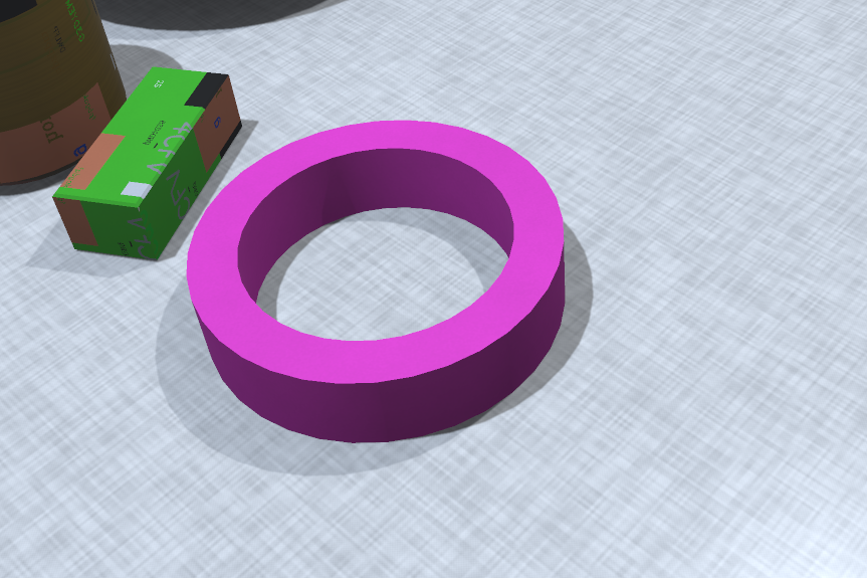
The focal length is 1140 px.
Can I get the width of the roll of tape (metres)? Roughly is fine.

roughly 0.1m

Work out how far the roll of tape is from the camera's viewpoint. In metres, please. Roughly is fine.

roughly 0.28m

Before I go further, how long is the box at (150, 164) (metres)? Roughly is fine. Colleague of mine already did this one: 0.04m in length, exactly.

0.04m

